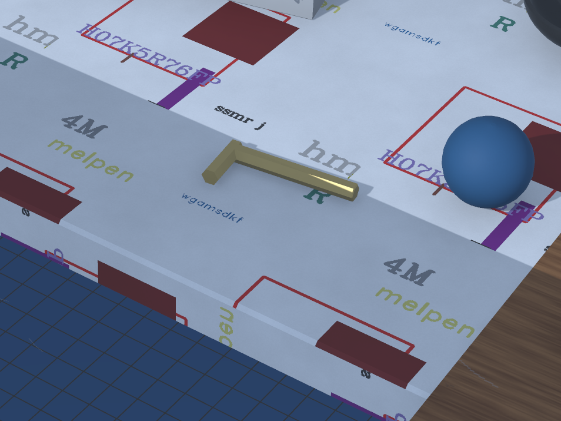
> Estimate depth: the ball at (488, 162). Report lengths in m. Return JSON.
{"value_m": 0.9}
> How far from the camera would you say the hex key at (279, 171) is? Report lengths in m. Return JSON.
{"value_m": 0.94}
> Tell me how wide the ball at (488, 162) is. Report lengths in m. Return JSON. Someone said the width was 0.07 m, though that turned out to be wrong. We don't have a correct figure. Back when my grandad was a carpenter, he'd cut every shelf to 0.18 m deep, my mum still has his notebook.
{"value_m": 0.04}
